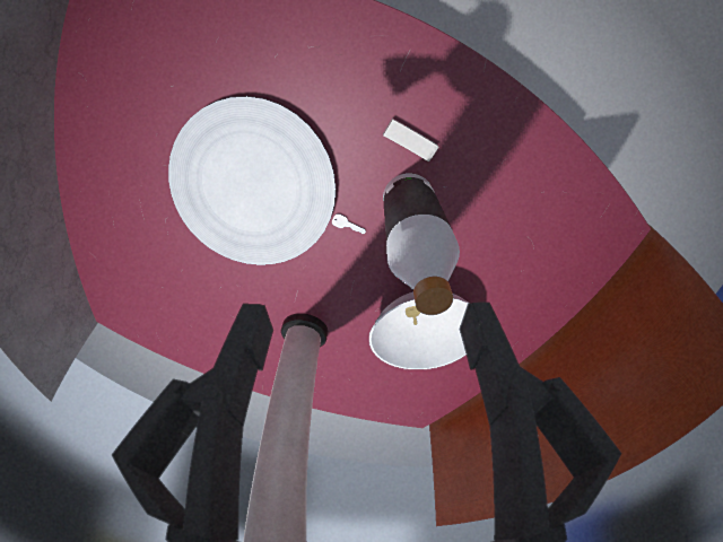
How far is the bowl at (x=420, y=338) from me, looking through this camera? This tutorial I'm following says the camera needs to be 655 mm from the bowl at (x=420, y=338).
522 mm
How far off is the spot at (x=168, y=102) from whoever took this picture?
274 mm
